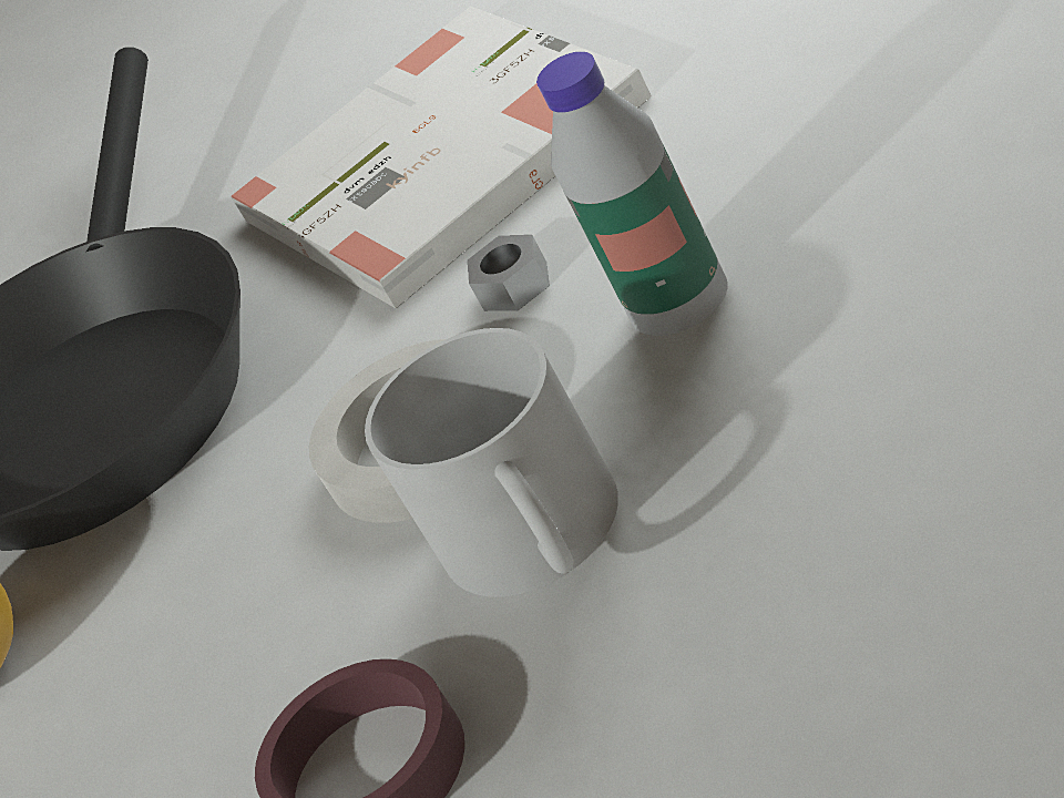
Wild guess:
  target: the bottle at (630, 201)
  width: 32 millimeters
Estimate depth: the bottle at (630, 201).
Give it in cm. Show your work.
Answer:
Real size ~ 5.3 cm
Edges: (576, 216), (674, 167)
Apparent size = sqrt((674 - 576)**2 + (216 - 167)**2) = 110 px
Focal length ~ 2400 px
Distance from the camera = focal length * real size / apparent size = 2400 * 5.3 / 110 = 115.6 cm
